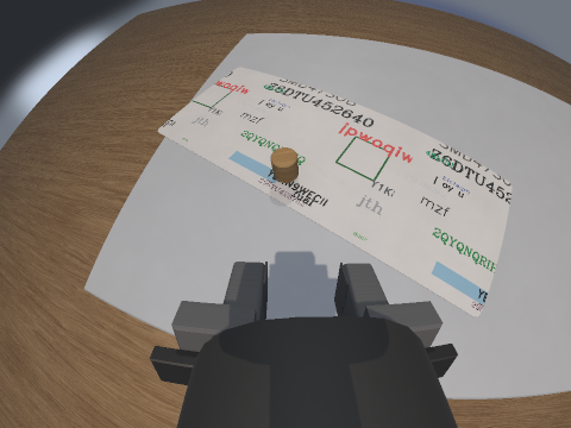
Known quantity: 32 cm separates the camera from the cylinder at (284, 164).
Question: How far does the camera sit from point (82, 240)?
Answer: 141.7 cm.

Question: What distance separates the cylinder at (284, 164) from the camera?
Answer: According to the information above, 32 cm.

